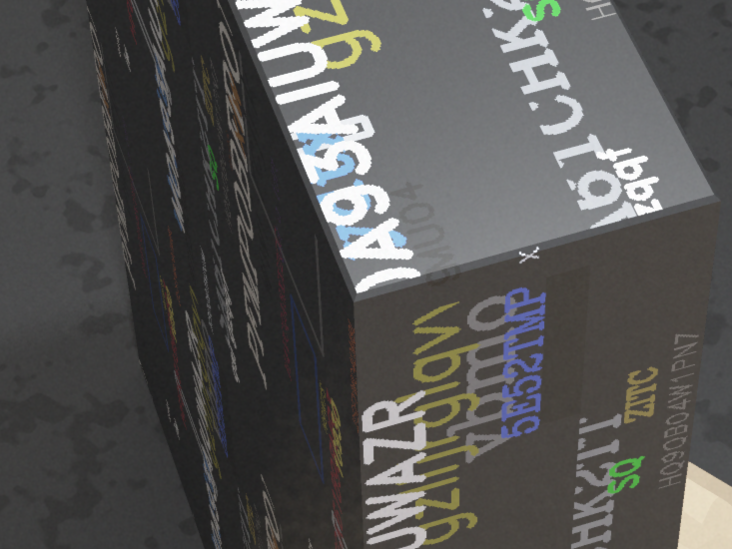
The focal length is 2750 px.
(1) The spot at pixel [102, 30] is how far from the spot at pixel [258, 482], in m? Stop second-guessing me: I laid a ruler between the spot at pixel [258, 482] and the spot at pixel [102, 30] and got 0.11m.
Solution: 0.11m
